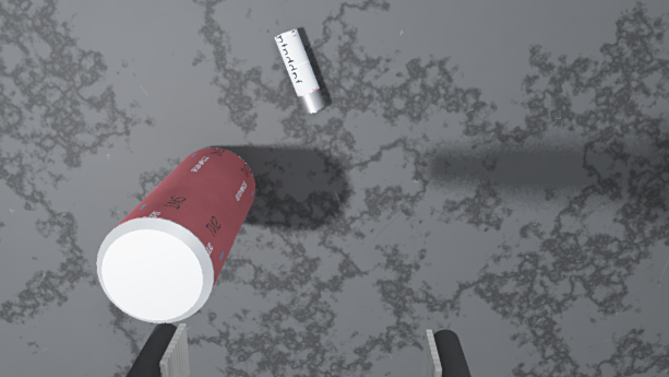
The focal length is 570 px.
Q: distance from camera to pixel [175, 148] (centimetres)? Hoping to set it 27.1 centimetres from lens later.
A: 37.4
